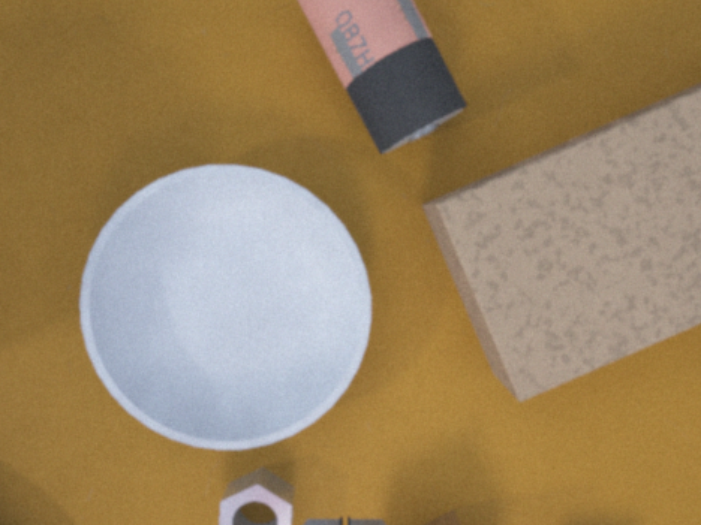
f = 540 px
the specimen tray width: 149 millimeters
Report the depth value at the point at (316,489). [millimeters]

approximately 212 millimeters

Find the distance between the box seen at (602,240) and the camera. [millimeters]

approximately 172 millimeters

